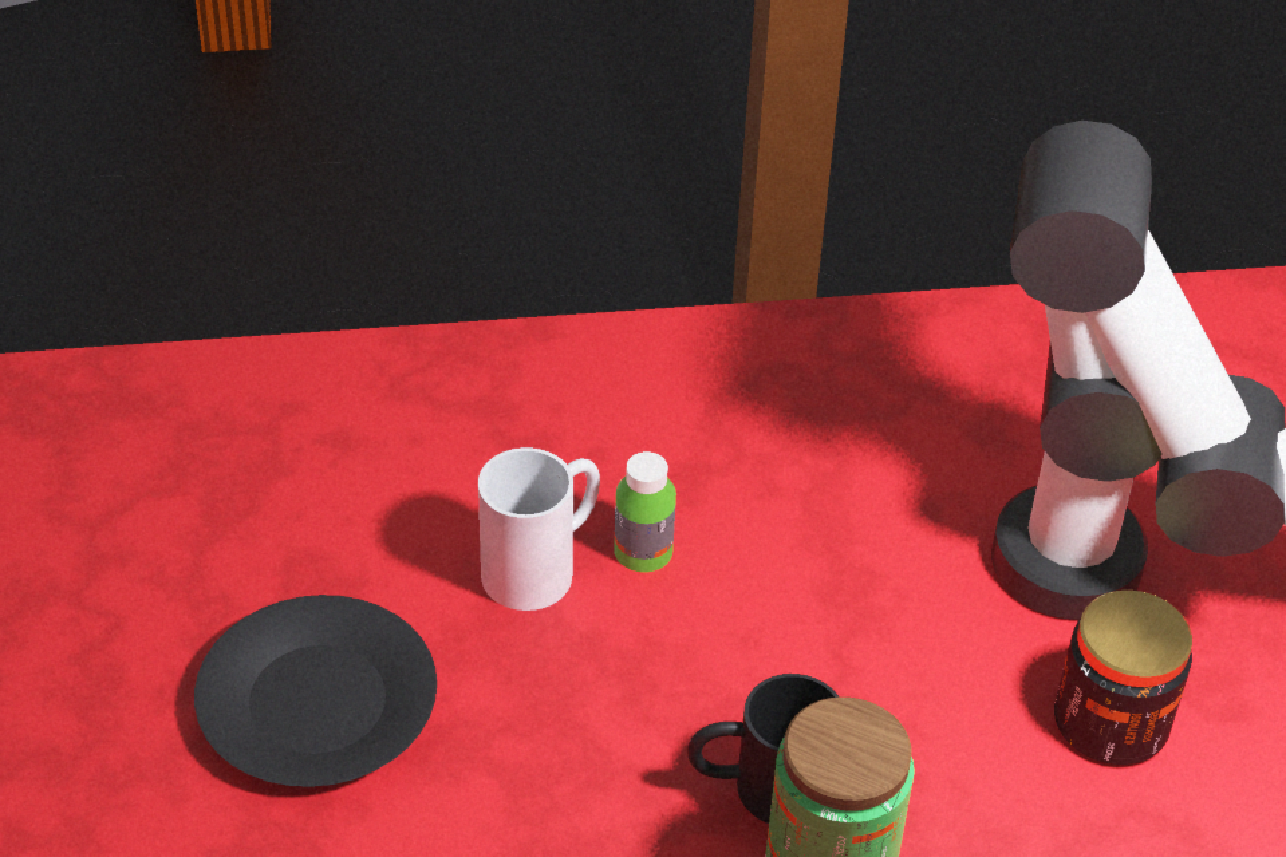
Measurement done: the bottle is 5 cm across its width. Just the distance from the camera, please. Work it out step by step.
Physical span ≈ 5.0 cm (as stated)
Endpoints: (615, 511), (674, 513)
Span in pixels = √((674 - 615)² + (513 - 511)²) = 59 px
Focal length ≈ 2380 px
Distance from the camera = focal length · physical span / span in pixels = 2380 · 5.0 / 59 = 201.7 cm
